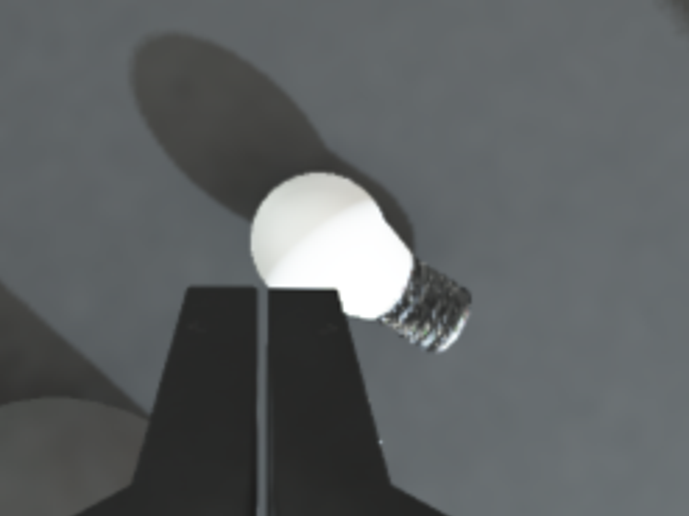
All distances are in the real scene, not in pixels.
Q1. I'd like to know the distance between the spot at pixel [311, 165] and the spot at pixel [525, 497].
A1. 7cm

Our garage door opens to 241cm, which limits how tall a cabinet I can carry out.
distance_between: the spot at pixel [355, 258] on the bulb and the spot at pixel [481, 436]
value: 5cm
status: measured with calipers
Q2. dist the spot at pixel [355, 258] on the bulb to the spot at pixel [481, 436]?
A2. 5cm

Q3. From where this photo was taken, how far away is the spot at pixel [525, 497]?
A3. 19cm

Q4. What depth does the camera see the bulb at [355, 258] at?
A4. 15cm

